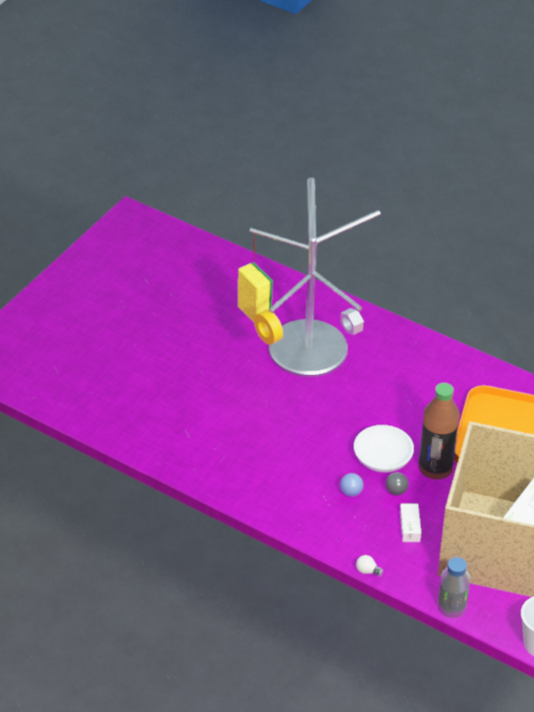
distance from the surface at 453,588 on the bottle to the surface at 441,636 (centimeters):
103
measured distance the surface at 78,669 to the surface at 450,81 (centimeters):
224
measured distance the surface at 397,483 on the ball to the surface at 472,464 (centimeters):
13
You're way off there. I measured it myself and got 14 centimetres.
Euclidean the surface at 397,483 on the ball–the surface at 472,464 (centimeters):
14
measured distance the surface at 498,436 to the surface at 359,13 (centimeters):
289
